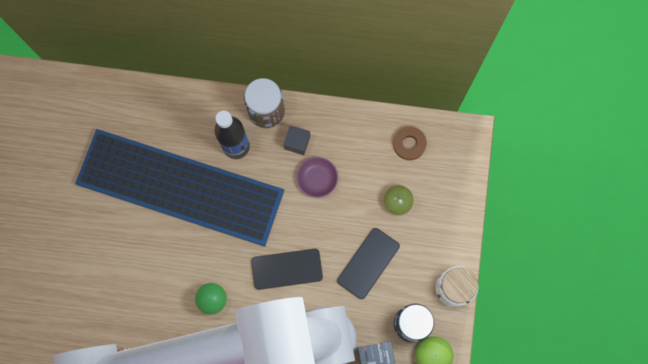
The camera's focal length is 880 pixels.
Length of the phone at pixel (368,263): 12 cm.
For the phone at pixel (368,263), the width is 6 cm.
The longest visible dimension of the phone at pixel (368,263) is 12 cm.
